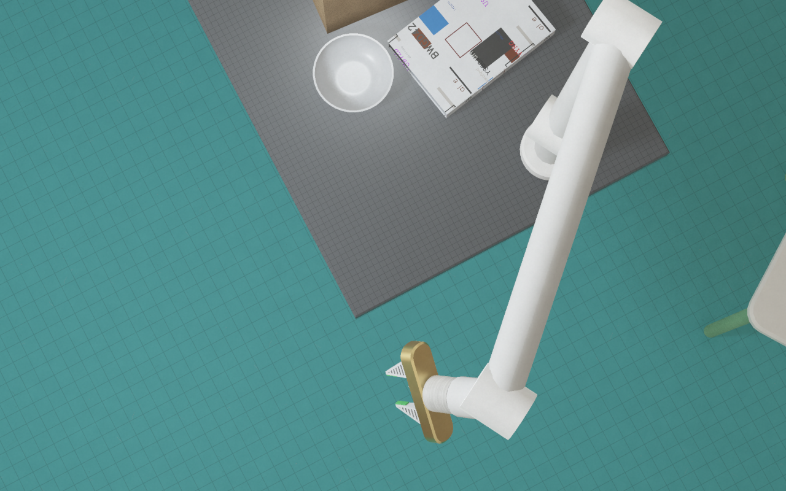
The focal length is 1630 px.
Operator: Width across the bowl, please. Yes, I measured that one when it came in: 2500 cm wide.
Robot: 2500 cm can't be right. It looks like about 13 cm.
